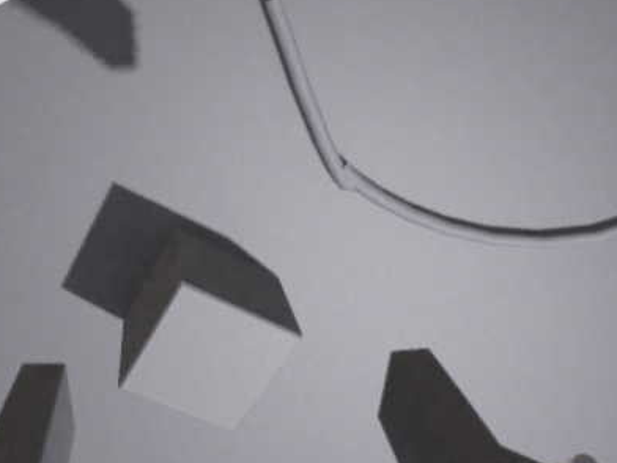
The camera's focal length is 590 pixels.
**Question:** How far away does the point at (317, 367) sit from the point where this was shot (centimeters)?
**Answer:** roughly 26.2 cm

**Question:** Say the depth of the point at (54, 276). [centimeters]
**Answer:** roughly 21.6 cm

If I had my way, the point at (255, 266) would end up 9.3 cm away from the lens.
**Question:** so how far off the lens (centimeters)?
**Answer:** roughly 23.4 cm

